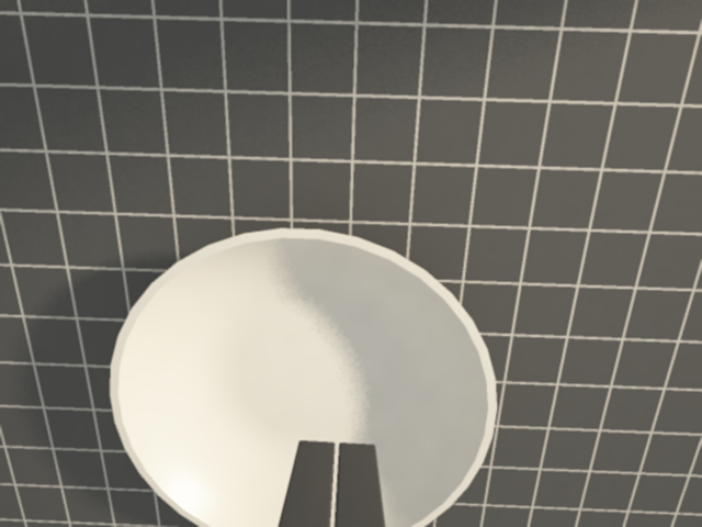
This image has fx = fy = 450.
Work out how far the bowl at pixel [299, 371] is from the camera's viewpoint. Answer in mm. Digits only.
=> 183
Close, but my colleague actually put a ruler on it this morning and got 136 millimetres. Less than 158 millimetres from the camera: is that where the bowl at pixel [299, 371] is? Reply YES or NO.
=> YES
